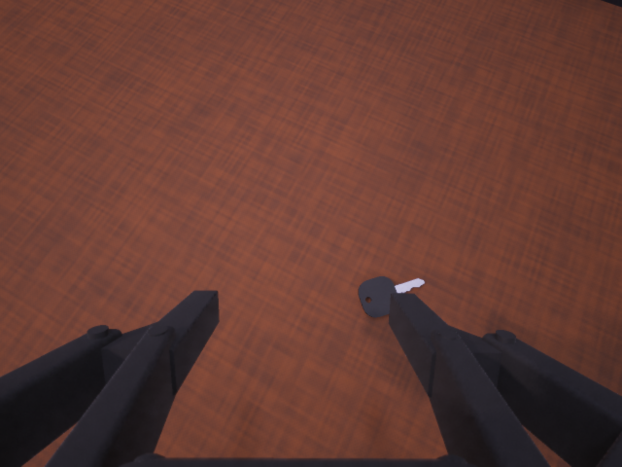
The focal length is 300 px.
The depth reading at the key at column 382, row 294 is 19.9 centimetres.
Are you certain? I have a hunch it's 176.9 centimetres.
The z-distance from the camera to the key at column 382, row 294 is 19.9 centimetres.
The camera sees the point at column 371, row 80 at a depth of 25.2 centimetres.
